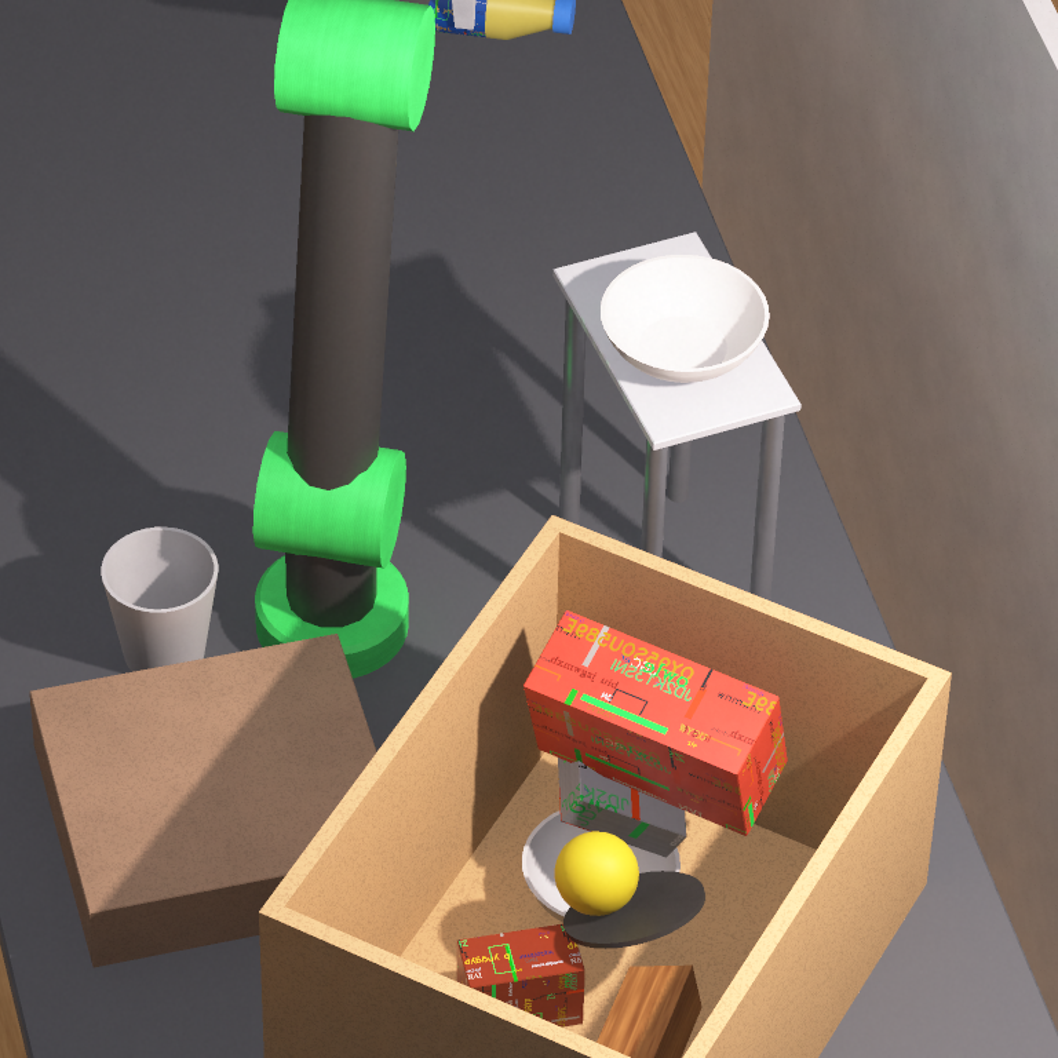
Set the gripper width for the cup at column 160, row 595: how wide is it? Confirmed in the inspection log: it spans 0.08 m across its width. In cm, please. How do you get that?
Physical size ≈ 8.0 cm, as given
There's nothing to calculate: the width is 8.0 cm.
